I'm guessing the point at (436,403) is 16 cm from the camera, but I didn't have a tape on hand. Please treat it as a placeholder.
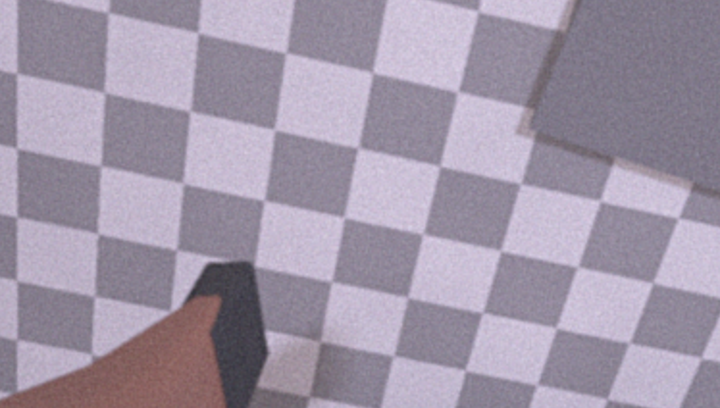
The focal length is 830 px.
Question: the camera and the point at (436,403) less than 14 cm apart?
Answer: no

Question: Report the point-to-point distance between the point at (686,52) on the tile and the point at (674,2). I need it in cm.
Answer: 1 cm

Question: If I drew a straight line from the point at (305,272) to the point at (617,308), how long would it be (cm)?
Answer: 8 cm

